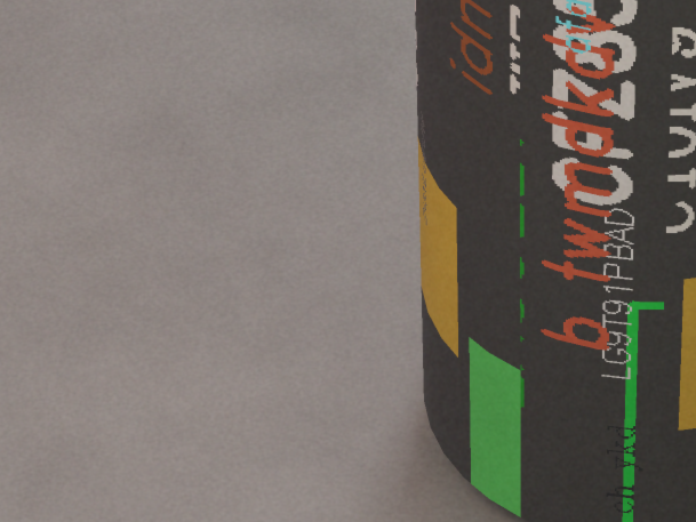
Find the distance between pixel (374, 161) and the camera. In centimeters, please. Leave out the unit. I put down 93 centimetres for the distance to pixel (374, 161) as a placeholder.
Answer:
66.3
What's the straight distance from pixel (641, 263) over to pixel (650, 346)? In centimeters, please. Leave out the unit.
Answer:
1.6
